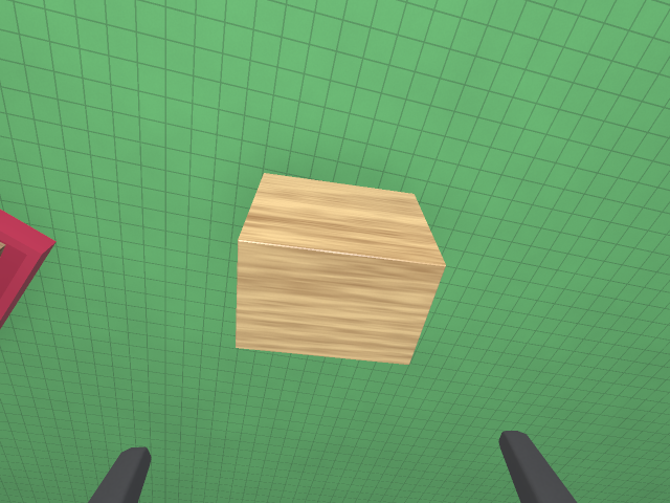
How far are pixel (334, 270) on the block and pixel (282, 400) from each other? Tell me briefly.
The 3D distance between pixel (334, 270) on the block and pixel (282, 400) comes to 20.1 centimetres.
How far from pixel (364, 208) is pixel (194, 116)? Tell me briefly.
Pixel (194, 116) and pixel (364, 208) are 9.9 centimetres apart.
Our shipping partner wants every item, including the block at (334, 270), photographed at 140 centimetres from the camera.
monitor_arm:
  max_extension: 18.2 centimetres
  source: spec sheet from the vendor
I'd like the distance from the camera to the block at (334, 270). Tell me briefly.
The block at (334, 270) sits 16.1 centimetres from the camera.
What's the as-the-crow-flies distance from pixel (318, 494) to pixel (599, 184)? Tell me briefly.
Between pixel (318, 494) and pixel (599, 184), the distance is 37.9 centimetres.
